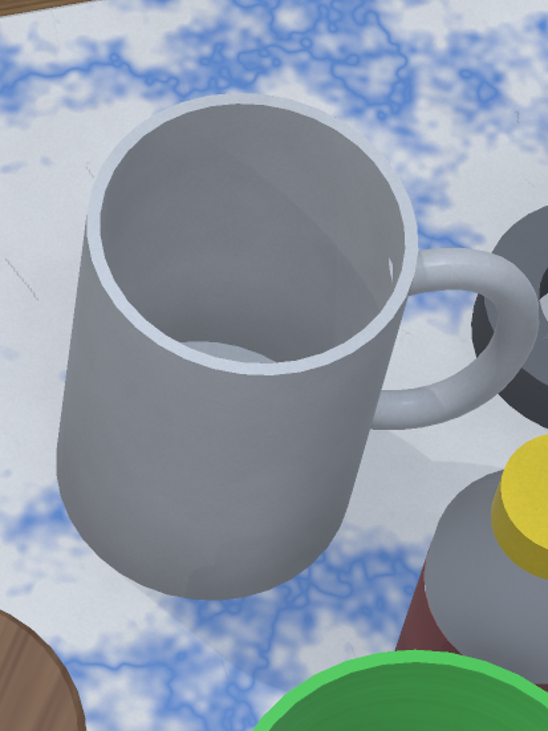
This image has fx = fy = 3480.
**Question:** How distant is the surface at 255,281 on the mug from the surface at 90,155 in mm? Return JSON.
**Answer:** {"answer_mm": 79}

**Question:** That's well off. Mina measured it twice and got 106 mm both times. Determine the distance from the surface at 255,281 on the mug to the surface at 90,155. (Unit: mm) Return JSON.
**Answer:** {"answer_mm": 106}

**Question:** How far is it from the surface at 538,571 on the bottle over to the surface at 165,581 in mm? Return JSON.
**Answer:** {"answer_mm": 167}

